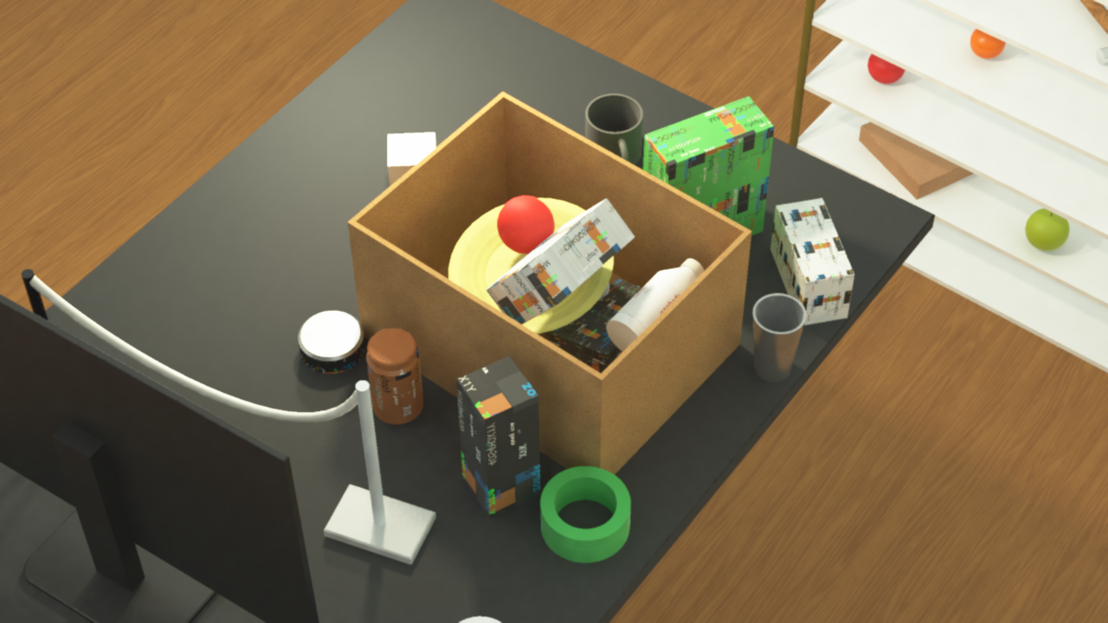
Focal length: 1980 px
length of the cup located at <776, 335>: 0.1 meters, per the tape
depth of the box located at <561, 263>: 2 meters
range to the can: 2.2 meters
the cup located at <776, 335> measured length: 0.1 meters
